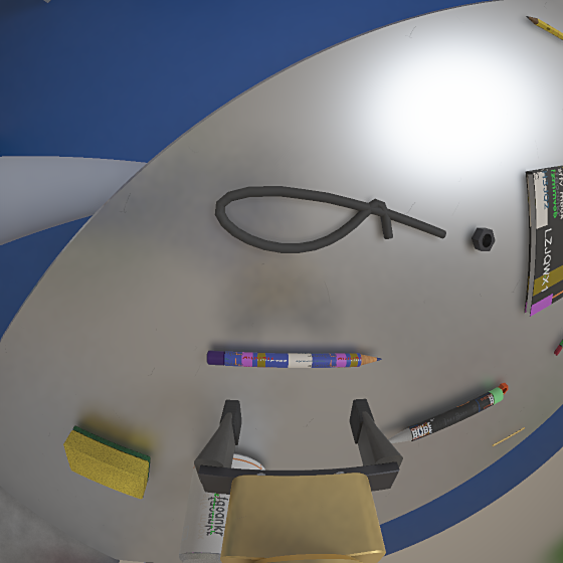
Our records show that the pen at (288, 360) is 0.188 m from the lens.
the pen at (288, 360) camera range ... 0.188 m.
